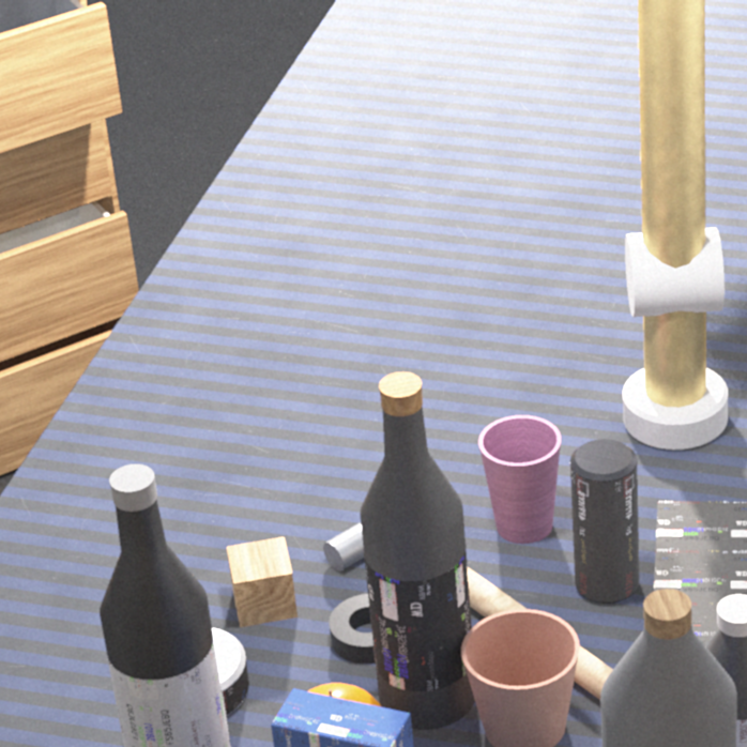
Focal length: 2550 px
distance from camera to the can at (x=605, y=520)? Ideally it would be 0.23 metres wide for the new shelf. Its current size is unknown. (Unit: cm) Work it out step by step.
Actual size ≈ 5.2 cm
Opposite edges: (572, 521), (638, 520)
Size in pixels = sqrt((638 - 572)^2 + (521 - 520)^2) = 66 px
Depth = focal length * actual size / size in pixels = 2550 * 5.2 / 66 = 200.9 cm
